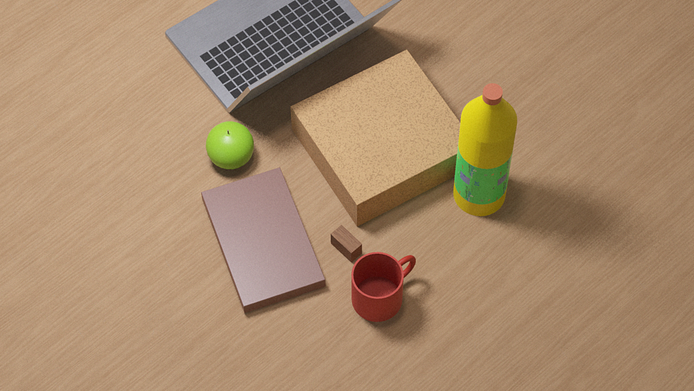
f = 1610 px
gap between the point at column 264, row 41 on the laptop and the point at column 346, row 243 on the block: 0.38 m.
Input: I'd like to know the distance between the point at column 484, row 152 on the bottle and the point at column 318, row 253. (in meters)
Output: 0.29
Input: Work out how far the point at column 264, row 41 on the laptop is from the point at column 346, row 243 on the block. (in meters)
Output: 0.38
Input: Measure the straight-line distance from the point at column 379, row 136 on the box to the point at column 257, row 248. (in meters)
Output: 0.24
